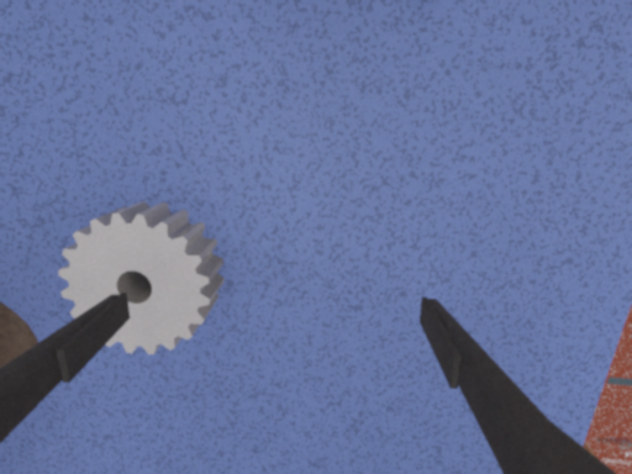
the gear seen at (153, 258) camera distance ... 15.1 cm.
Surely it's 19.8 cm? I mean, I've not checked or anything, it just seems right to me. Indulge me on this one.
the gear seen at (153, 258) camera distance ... 15.1 cm.
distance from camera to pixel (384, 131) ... 15.8 cm.
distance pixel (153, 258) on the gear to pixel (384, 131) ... 10.1 cm.
